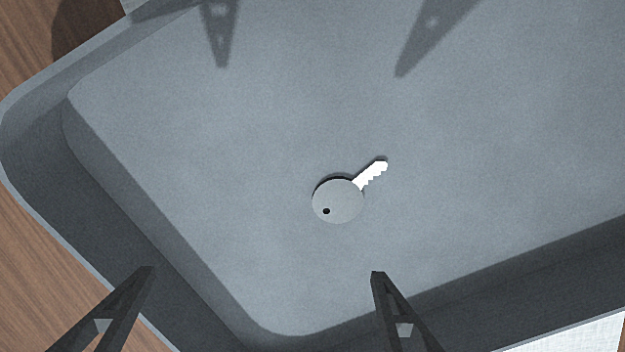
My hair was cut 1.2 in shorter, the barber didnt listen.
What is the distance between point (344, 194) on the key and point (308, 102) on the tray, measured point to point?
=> about 2 in
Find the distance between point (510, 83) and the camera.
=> about 6.5 in
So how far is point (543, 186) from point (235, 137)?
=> about 6.5 in
